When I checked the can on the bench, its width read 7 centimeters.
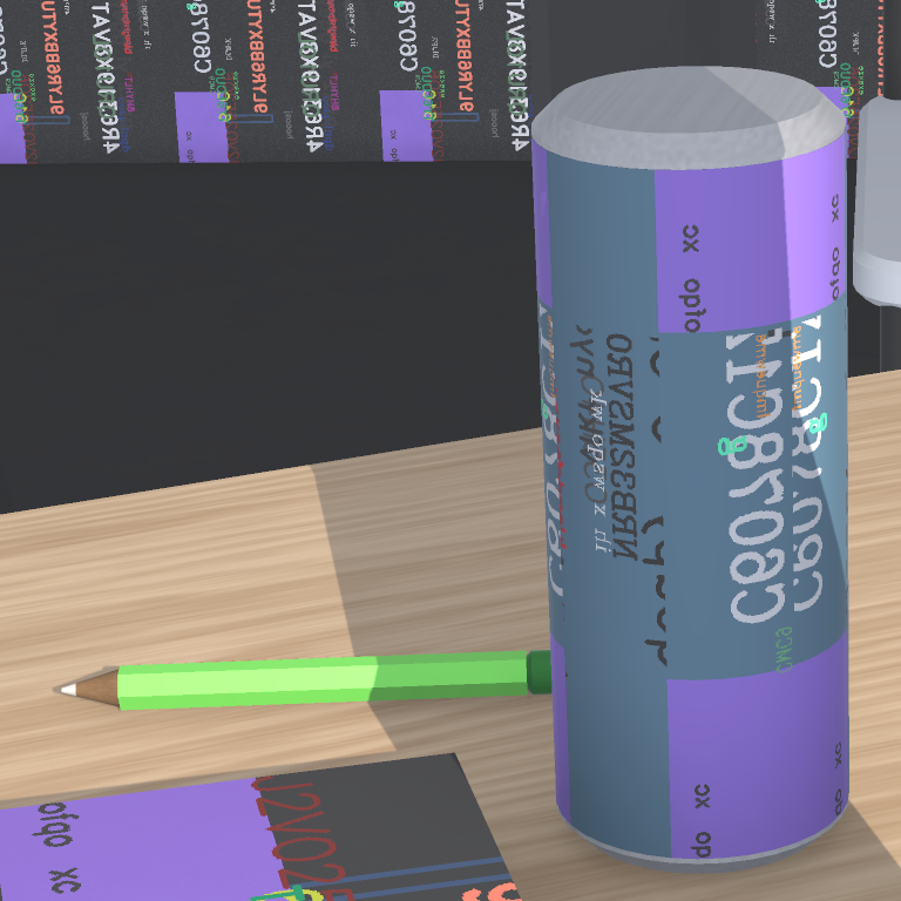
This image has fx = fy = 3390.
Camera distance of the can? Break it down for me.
Physical size ≈ 7.0 cm (from the question)
Edge pixels: (545, 470), (847, 469)
Size in pixels = √((847 − 545)² + (470 − 469)²) = 302 px
Distance from the camera = focal length × physical size ÷ size in pixels = 3390 × 7.0 ÷ 302 = 78.6 cm
